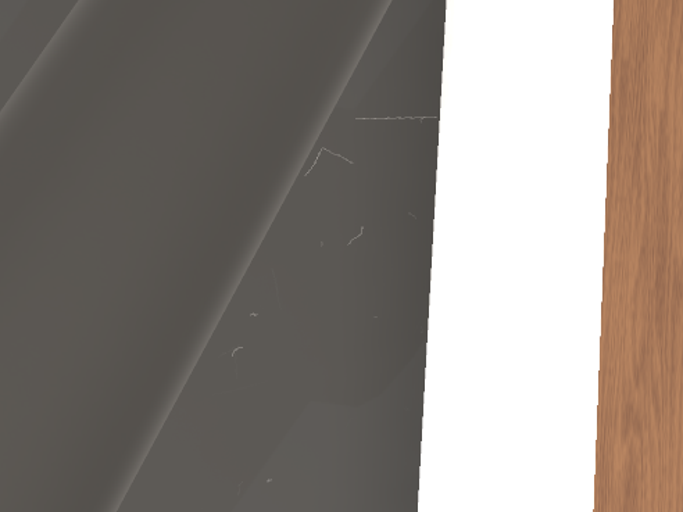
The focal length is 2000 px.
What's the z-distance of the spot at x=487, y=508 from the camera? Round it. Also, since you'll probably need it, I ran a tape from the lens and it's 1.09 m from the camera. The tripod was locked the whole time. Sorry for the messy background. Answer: 1.09 m
